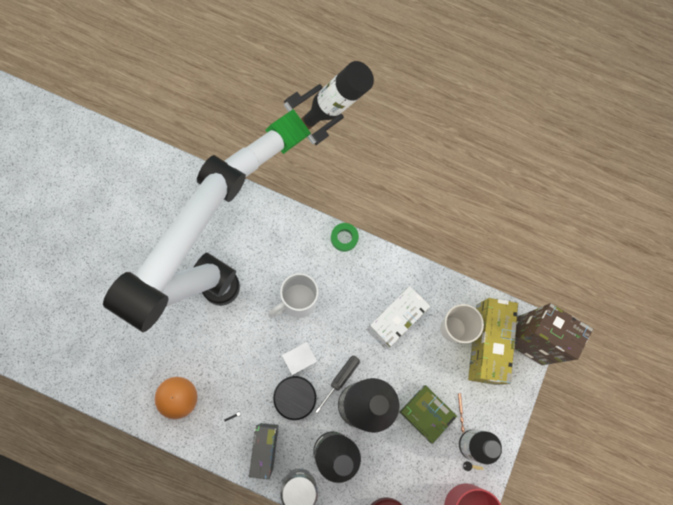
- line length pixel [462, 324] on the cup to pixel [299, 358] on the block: 0.35 m
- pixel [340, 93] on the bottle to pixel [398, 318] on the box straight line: 0.44 m
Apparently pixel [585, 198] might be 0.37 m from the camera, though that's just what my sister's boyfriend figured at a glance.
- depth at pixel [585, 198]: 2.17 m
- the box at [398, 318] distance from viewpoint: 1.24 m
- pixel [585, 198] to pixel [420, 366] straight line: 1.19 m
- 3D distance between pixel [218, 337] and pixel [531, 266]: 1.21 m
